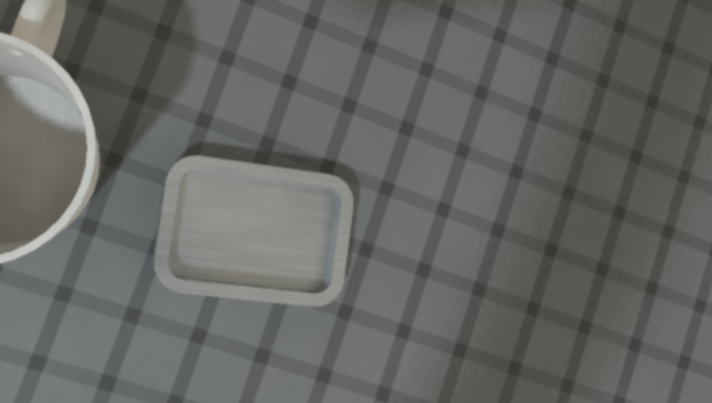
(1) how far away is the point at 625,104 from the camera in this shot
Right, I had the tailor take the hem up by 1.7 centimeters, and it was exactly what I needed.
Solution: about 52.5 centimeters
